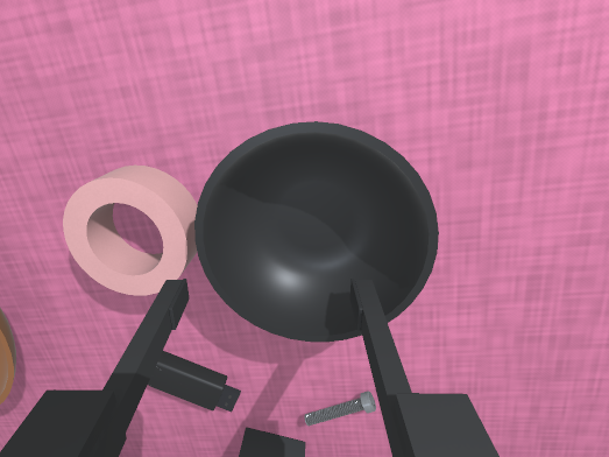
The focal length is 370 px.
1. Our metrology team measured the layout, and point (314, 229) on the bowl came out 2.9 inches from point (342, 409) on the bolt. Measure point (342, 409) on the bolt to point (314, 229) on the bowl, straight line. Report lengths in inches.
2.9 inches
